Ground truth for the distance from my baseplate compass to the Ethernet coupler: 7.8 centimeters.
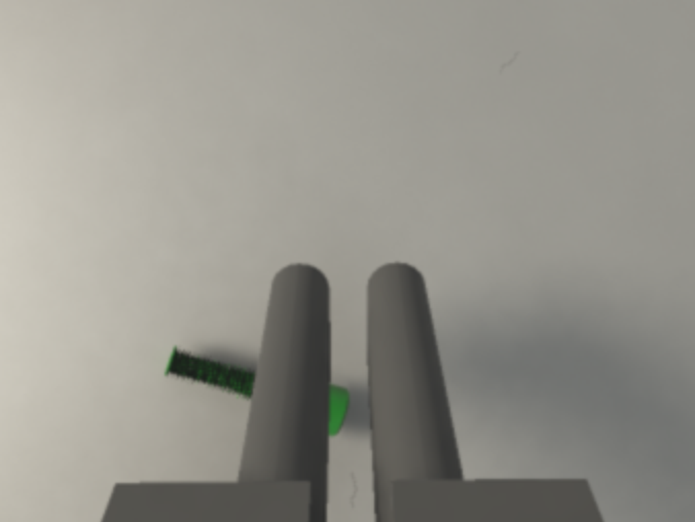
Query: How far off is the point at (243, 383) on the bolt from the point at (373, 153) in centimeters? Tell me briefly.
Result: About 5.4 centimeters.
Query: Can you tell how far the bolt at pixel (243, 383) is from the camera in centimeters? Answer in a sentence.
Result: I'd estimate 12.6 centimeters.
